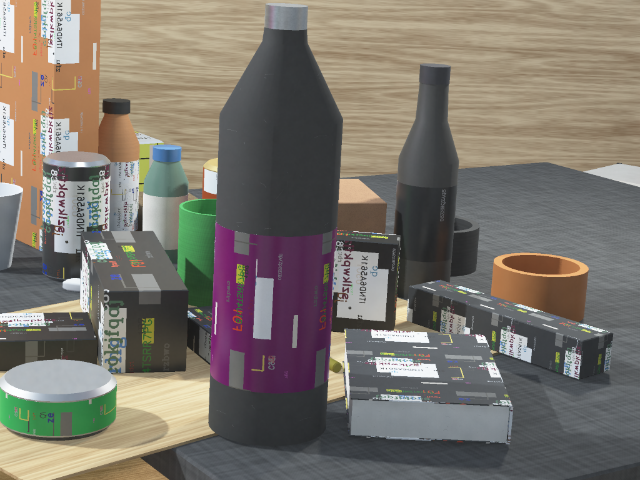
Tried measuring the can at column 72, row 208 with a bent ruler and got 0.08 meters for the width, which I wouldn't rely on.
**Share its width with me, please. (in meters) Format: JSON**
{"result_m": 0.06}

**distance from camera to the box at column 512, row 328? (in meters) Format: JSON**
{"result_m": 1.29}

